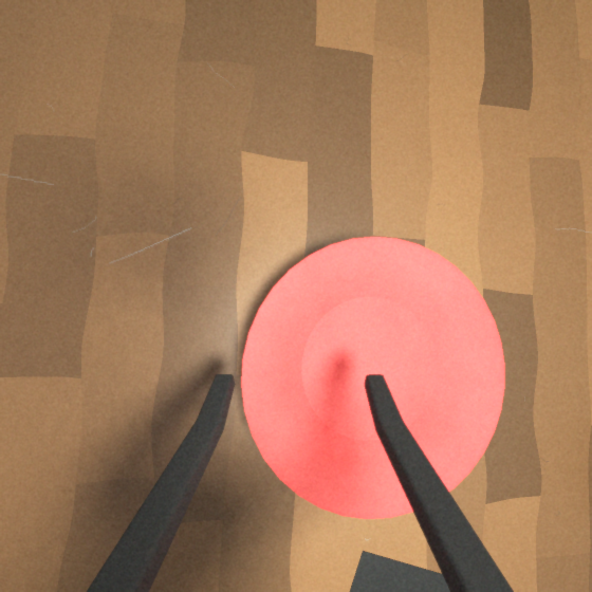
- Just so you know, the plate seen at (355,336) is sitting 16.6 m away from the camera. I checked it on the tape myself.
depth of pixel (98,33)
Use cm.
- around 15.9 cm
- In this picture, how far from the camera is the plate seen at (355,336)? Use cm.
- Roughly 16.6 cm. The 16.6 m figure must have the wrong number or unit.
